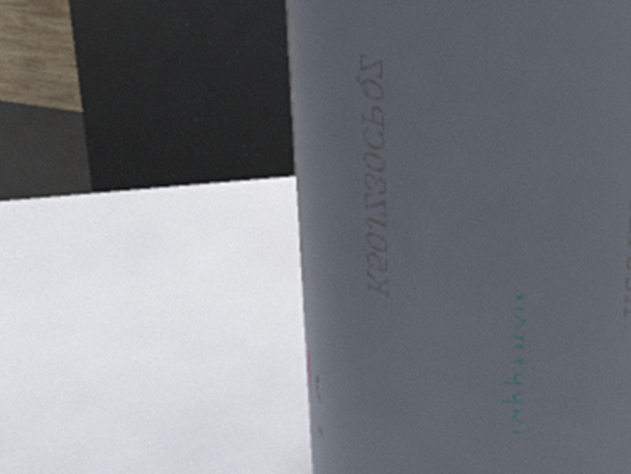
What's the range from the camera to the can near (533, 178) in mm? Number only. 184
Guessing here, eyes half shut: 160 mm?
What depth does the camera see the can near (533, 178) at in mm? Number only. 184
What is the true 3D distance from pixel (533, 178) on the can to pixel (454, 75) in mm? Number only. 16
